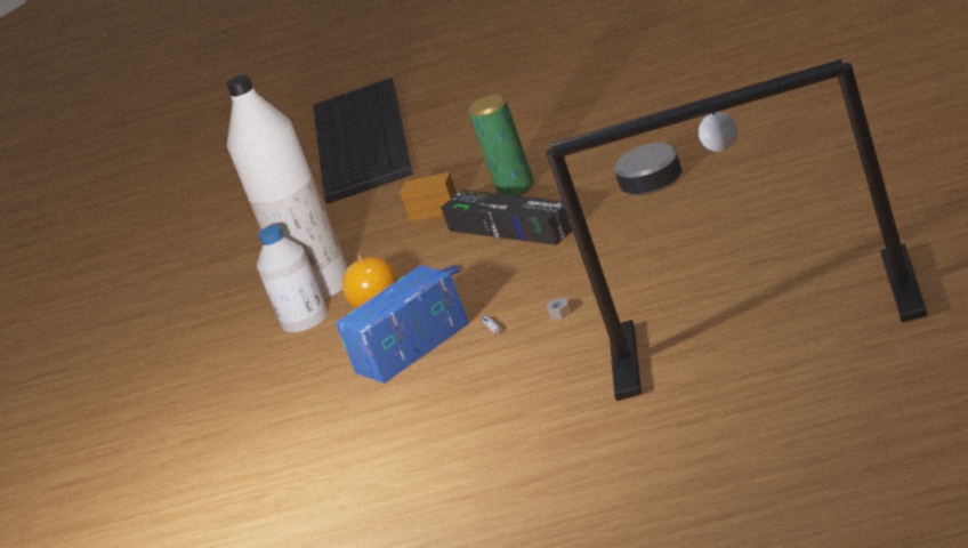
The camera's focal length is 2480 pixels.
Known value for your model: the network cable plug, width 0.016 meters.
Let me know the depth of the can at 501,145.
3.31 meters

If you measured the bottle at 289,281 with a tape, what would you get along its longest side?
0.14 meters

